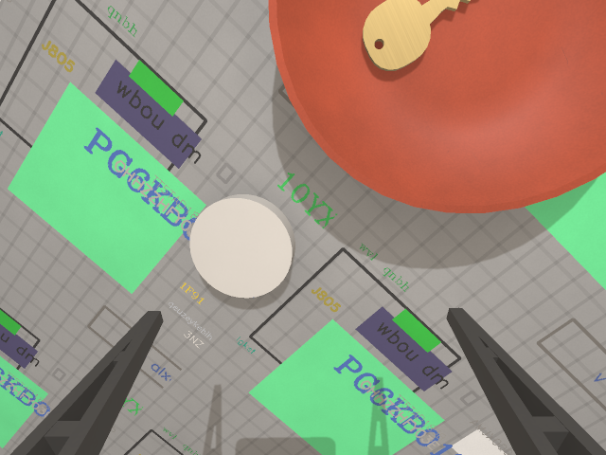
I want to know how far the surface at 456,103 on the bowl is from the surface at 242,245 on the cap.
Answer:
117 mm
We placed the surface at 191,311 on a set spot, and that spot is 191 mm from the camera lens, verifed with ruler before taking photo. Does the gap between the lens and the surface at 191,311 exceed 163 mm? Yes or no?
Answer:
Yes
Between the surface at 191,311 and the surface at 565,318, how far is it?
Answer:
199 mm
